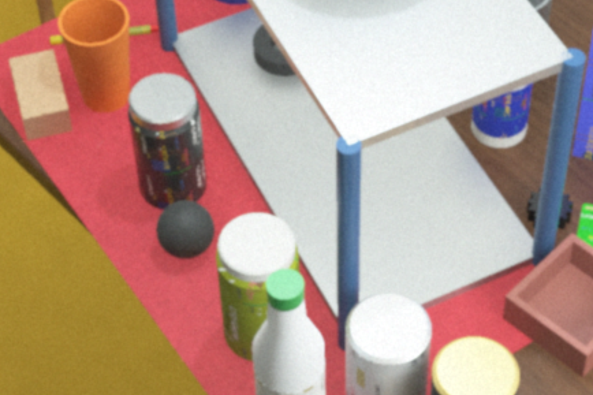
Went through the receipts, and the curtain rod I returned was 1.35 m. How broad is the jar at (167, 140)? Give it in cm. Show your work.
Distance ≈ 155.5 cm
Edge pixels: (133, 145), (201, 136)
Size in pixels = √((201 − 133)² + (145 − 136)²) = 69 px
Focal length ≈ 1630 px
Real size = distance × size in pixels ÷ focal length = 155.5 × 69 ÷ 1630 = 6.6 cm
